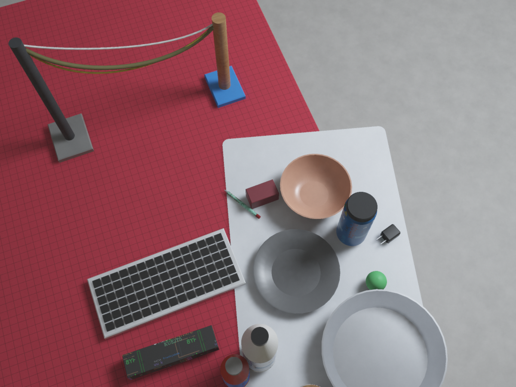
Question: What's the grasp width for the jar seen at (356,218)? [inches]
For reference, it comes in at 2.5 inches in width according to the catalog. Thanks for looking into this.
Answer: 2.5

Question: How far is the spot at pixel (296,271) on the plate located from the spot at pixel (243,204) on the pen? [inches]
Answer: 7.6

